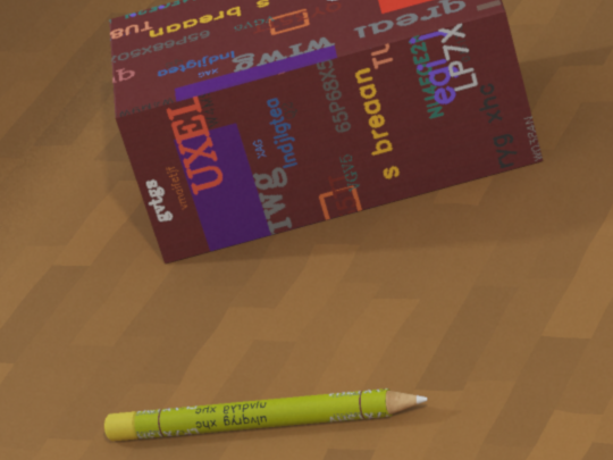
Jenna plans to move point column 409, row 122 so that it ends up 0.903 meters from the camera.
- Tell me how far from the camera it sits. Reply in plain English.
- I'd say 1.088 meters.
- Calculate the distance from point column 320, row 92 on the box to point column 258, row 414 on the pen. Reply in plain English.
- 0.149 meters
